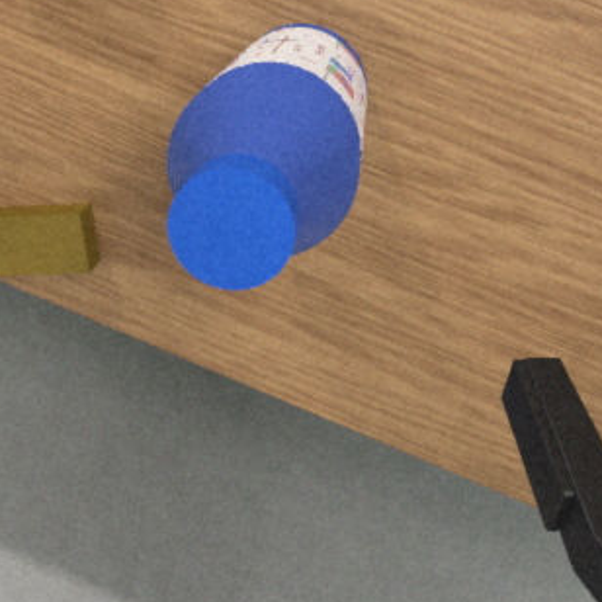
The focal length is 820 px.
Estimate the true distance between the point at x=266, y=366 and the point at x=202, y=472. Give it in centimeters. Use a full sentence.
Measured point to point, the point at x=266, y=366 and the point at x=202, y=472 are 41.4 centimeters apart.
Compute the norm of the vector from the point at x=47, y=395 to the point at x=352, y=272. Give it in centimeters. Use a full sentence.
The direct distance between the point at x=47, y=395 and the point at x=352, y=272 works out to 50.1 centimeters.
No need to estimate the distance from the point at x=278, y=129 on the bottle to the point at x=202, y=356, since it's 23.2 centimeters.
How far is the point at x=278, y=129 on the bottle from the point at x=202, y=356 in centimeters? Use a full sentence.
Going straight from the point at x=278, y=129 on the bottle to the point at x=202, y=356 covers 23.2 centimeters.
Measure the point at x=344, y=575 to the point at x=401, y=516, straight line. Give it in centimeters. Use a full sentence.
Measured point to point, the point at x=344, y=575 and the point at x=401, y=516 are 13.8 centimeters apart.
